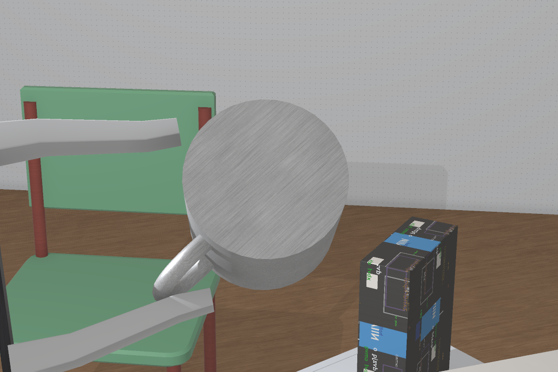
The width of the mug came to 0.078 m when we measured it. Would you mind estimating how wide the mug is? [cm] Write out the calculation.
Real size = 7.8 cm (your figure)
There's nothing to calculate: the width is 7.8 cm.
